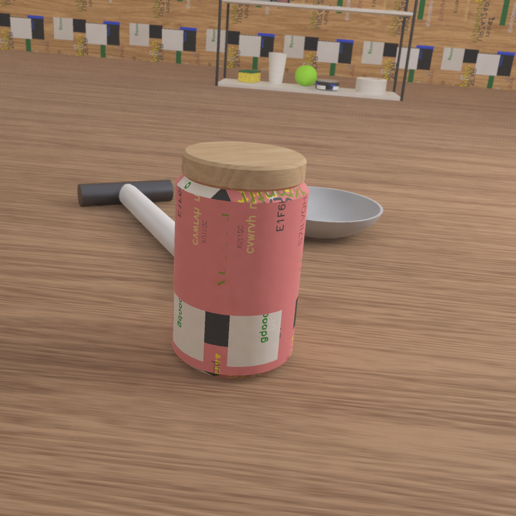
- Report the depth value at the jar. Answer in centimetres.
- 35.5 centimetres.
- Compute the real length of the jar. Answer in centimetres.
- 15.3 centimetres.
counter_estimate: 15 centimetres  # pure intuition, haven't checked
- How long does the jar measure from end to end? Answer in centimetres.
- 15.3 centimetres.
